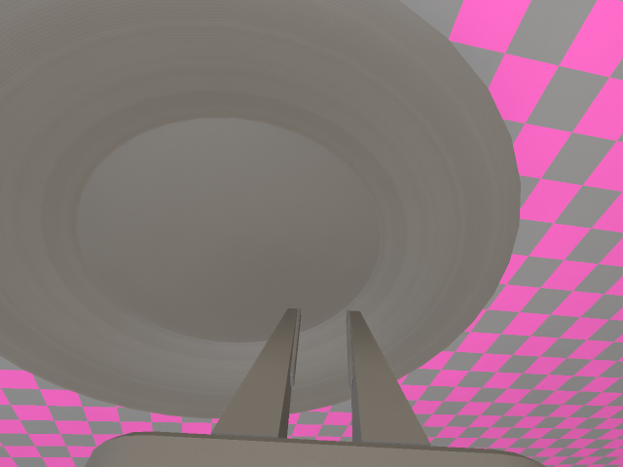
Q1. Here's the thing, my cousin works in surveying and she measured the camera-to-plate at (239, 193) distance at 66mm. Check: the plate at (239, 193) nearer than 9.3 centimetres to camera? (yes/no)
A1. yes

